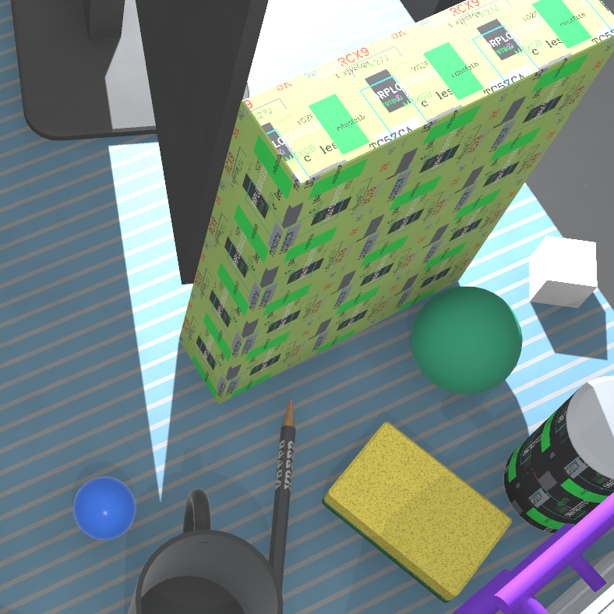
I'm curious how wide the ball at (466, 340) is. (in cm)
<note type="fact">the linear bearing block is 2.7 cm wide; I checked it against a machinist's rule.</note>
7.1
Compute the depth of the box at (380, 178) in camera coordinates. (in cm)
67.8
